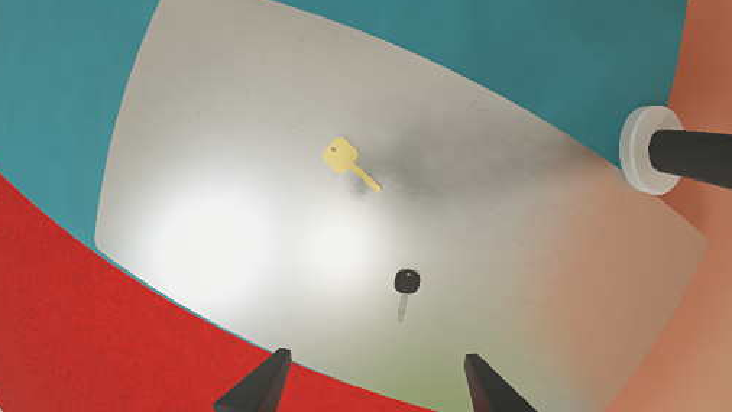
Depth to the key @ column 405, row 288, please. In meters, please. About 0.307 metres
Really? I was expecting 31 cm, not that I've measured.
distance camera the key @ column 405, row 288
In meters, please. About 0.307 metres
